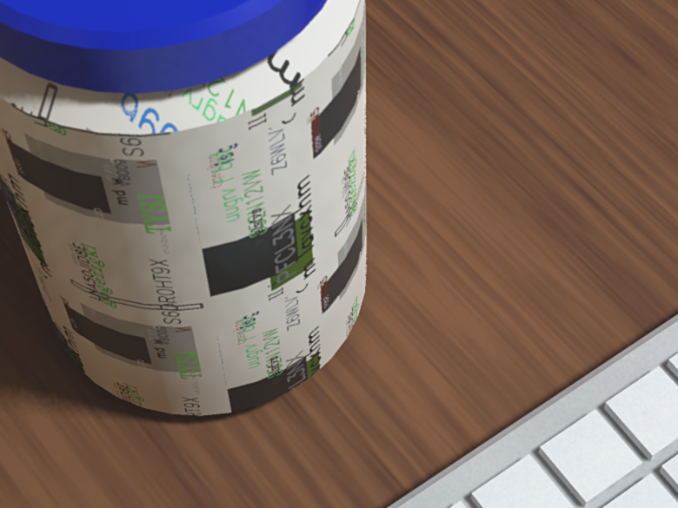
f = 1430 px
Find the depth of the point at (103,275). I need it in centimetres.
The point at (103,275) sits about 28.6 cm away.
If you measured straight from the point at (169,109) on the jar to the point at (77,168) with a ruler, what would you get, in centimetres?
About 2.3 cm.
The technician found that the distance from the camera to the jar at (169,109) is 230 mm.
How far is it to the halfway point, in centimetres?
It works out to 11.5 cm.
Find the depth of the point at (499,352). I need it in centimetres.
32.9 cm from the camera.
